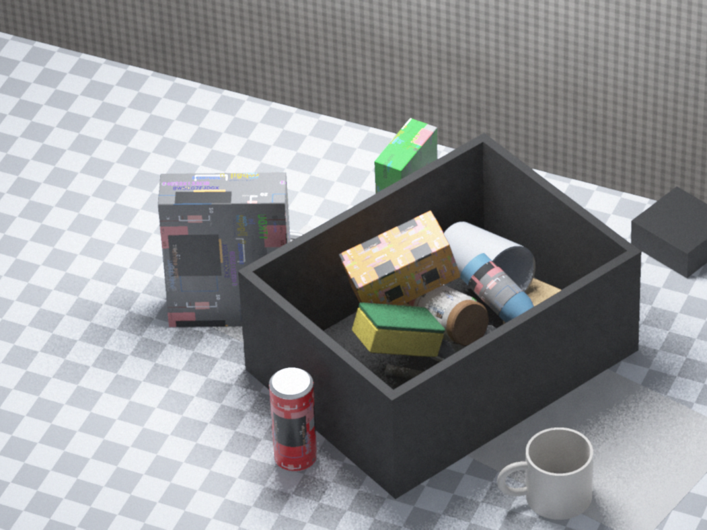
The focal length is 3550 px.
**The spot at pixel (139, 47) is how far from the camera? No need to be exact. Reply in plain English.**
The spot at pixel (139, 47) has a depth from the camera of 5.2 meters.

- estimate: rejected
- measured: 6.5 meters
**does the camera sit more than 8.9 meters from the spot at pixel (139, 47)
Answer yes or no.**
no

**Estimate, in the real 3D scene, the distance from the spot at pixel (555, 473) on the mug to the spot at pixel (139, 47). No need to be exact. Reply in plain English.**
Going straight from the spot at pixel (555, 473) on the mug to the spot at pixel (139, 47) covers 1.5 meters.

